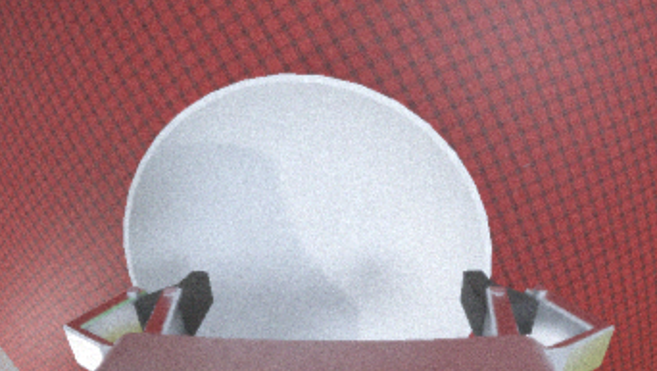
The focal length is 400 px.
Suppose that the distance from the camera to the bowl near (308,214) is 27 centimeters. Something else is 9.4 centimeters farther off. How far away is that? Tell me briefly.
It works out to 36.4 centimeters.
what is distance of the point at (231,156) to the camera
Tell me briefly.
The depth is 25.3 centimeters.
